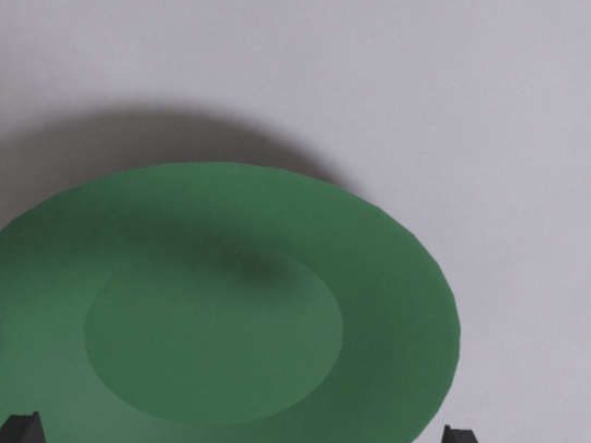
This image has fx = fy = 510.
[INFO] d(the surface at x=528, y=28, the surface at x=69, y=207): 12 cm.
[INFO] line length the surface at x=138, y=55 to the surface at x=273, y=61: 3 cm.
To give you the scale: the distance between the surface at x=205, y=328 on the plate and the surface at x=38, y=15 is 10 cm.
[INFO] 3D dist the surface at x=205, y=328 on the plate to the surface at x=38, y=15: 10 cm.
